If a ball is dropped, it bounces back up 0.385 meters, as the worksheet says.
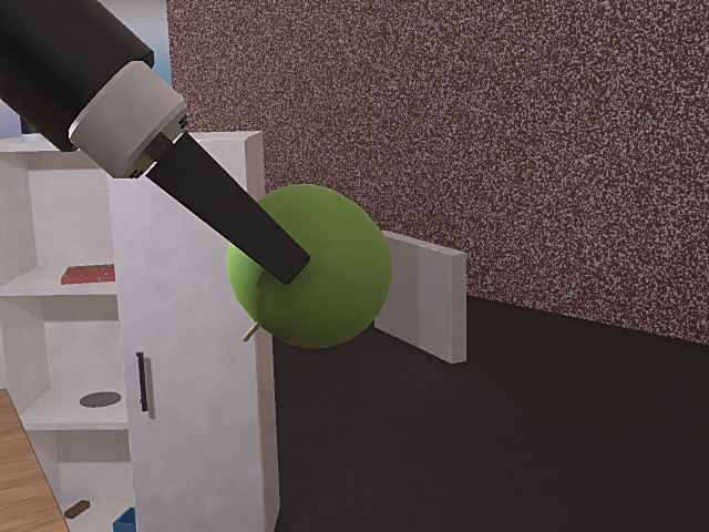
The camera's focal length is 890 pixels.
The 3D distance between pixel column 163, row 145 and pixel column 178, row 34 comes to 5.631 meters.
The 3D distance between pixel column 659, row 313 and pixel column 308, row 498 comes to 1.873 meters.
